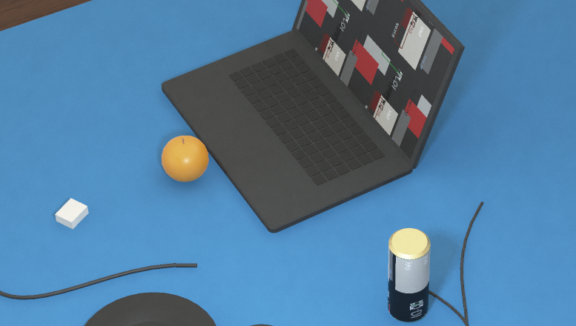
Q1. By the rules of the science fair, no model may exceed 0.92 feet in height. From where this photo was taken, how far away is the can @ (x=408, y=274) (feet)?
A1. 7.7 feet

